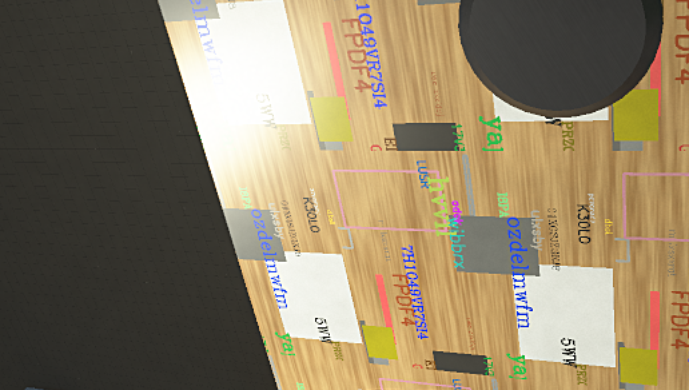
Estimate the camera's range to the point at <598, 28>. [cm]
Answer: 18 cm
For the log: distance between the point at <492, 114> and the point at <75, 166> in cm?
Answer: 151.4 cm
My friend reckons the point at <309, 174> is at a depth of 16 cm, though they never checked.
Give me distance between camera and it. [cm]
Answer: 41.1 cm
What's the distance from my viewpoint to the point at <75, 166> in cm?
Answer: 170.8 cm
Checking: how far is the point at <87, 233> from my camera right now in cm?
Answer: 181.3 cm
